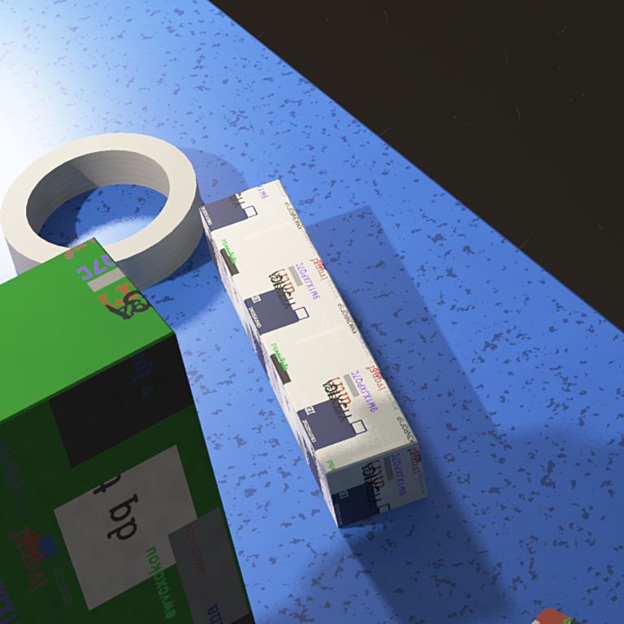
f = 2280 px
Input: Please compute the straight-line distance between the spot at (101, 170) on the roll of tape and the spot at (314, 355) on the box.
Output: about 0.219 m
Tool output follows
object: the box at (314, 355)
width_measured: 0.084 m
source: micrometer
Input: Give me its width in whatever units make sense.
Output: 0.084 m
